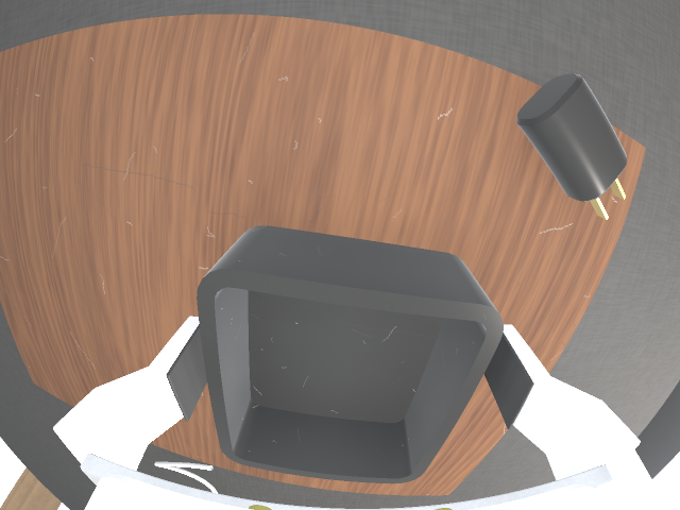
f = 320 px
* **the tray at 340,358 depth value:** 0.141 metres
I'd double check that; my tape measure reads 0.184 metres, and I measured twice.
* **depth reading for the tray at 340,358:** 0.184 metres
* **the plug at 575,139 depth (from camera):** 0.103 metres
